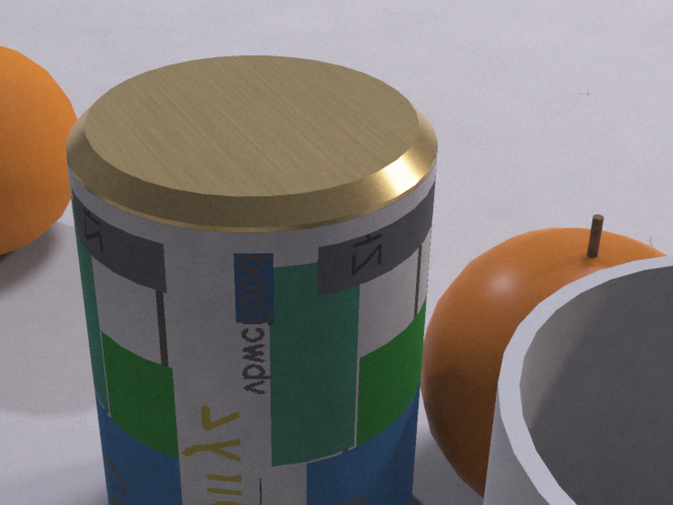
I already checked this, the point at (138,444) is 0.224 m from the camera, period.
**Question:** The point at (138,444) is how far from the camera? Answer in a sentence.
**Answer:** No need to estimate: it's 0.224 m.

